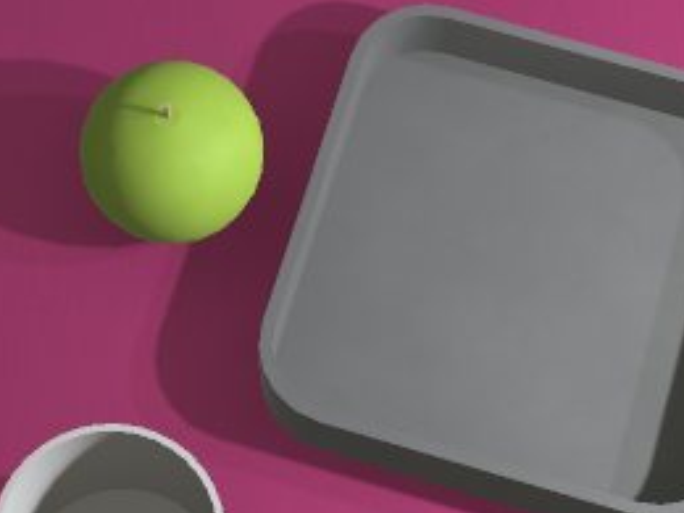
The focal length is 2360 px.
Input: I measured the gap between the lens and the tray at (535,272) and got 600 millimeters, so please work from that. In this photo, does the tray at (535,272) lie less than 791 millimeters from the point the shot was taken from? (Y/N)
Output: Y
